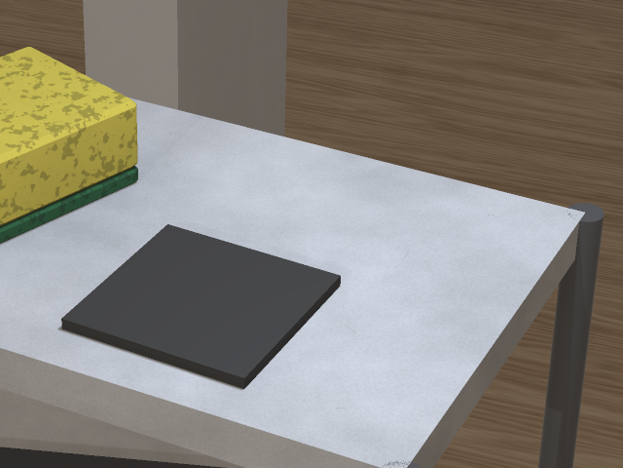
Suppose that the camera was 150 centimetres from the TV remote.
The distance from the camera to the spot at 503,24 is 329.7 centimetres.
